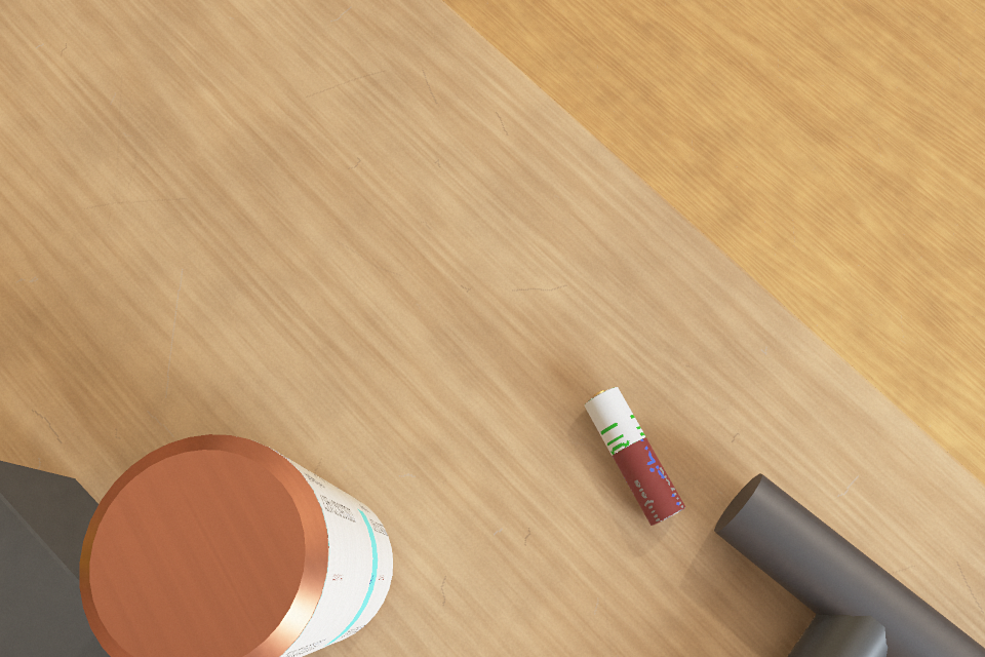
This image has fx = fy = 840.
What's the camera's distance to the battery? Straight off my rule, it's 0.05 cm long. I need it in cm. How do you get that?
0.05 cm can't be right, so I'll go by the picture.
Physical size ≈ 5.0 cm
Edges: (598, 392), (668, 517)
Apparent size = √((668 - 598)² + (517 - 392)²) = 143 px
Depth = focal length × physical size / apparent size = 840 × 5.0 / 143 = 29.4 cm
